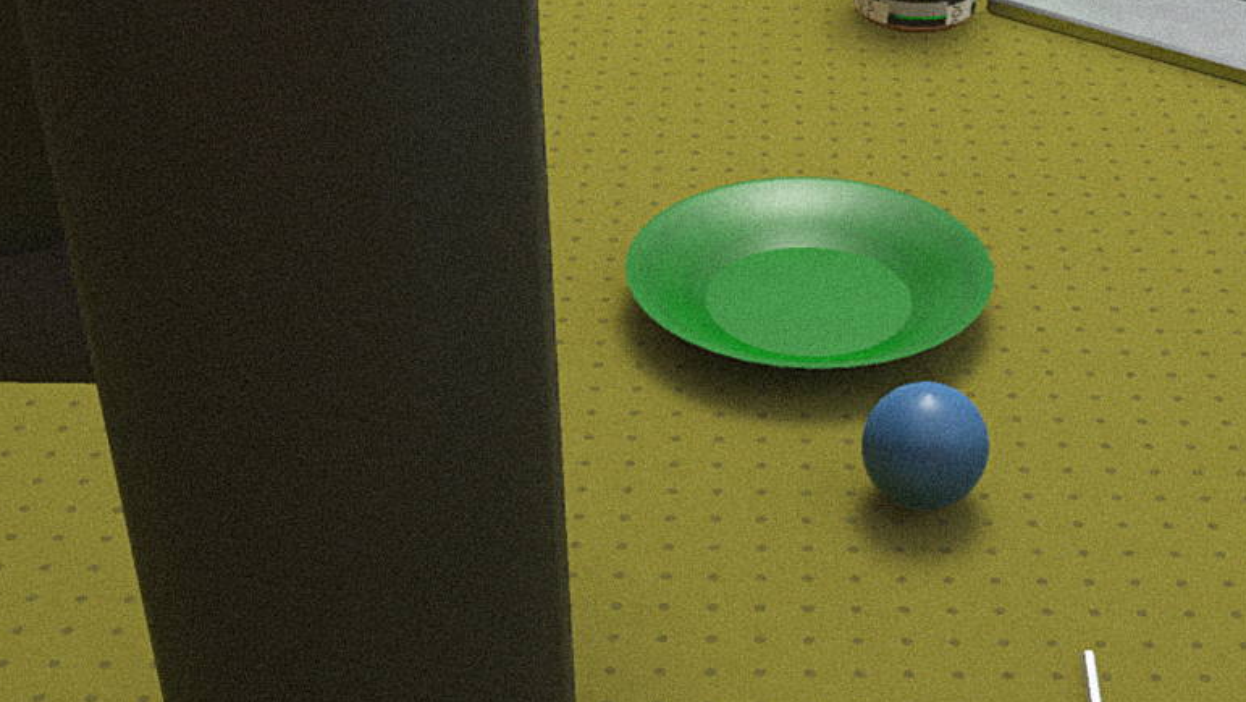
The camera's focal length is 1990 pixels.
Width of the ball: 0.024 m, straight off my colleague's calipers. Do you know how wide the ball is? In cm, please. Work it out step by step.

True span = 2.4 cm (given)
There's nothing to calculate: the width is 2.4 cm.
